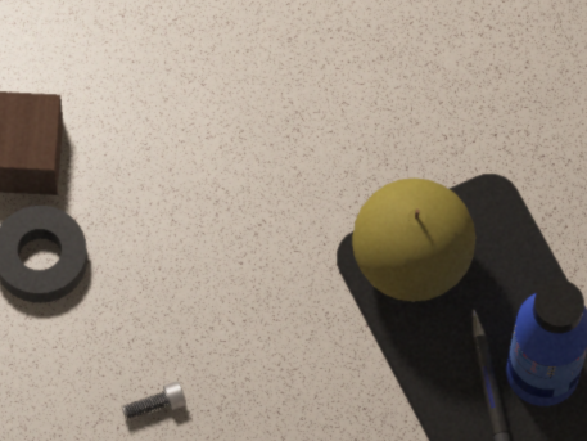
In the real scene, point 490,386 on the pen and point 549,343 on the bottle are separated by 9 cm, point to point.
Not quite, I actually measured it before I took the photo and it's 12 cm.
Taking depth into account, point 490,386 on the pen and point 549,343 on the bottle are 12 cm apart.
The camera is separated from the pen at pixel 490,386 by 297 cm.
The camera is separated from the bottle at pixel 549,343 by 286 cm.
